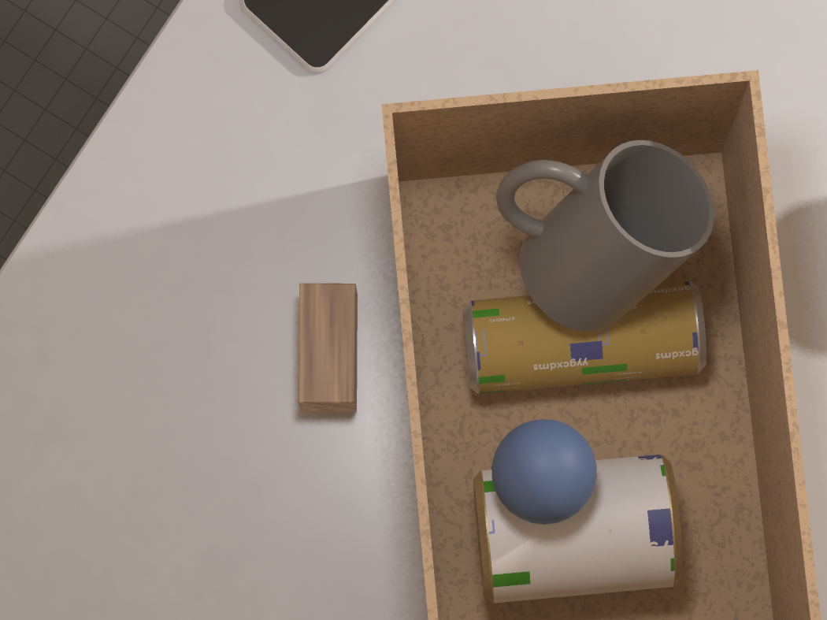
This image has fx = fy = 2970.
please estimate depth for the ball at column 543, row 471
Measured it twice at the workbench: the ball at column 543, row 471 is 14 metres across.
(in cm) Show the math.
14 metres can't be right, so I'll go by the picture.
True size ≈ 5.6 cm
Edges: (507, 434), (580, 508)
Size in the image = √((580 − 507)² + (508 − 434)²) = 104 px
Depth = focal length × true size ÷ size in the image = 2970 × 5.6 ÷ 104 = 159.9 cm
